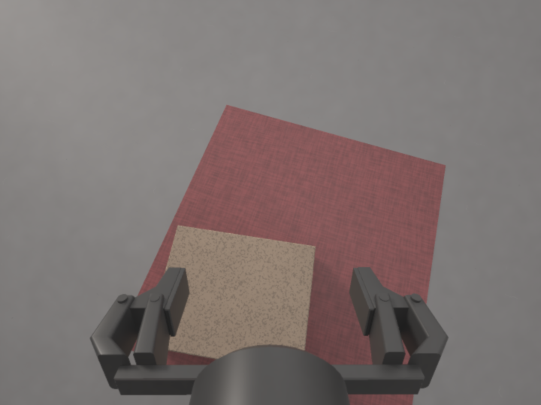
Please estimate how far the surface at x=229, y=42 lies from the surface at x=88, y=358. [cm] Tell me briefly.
Straight line: 37.5 cm.

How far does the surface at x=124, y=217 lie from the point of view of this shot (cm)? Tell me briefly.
Looks like 29.2 cm.

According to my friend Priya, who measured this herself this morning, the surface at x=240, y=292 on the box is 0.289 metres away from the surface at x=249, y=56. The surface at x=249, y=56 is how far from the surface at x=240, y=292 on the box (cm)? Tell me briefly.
28.9 cm, as you mentioned.

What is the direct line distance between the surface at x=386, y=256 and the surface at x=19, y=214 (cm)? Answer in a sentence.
I get 37 cm.

